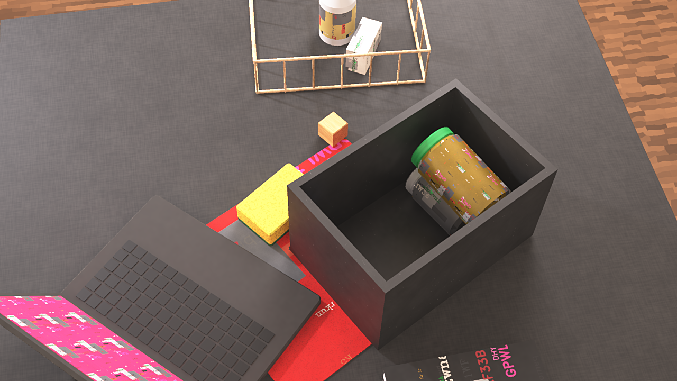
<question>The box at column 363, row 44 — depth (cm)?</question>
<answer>147.6</answer>
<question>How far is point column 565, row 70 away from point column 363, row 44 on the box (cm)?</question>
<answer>34.7</answer>
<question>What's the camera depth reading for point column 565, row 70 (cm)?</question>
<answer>151.8</answer>
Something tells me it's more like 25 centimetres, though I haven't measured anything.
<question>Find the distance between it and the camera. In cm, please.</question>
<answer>151.8</answer>
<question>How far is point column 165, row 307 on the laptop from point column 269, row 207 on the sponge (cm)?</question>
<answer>20.8</answer>
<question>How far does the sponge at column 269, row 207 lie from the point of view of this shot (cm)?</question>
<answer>131.2</answer>
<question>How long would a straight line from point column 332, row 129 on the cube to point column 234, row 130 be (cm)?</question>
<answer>16.2</answer>
